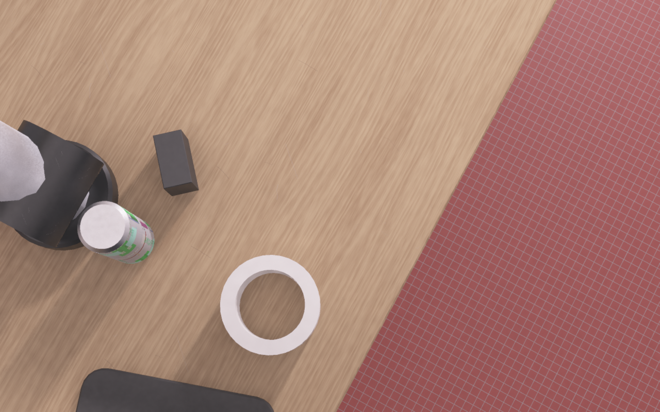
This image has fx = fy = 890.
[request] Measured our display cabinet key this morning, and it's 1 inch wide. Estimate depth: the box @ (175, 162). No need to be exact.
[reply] Around 39 inches.
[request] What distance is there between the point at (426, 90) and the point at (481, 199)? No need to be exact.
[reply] Around 27 inches.
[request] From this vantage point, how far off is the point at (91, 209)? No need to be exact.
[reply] Around 35 inches.
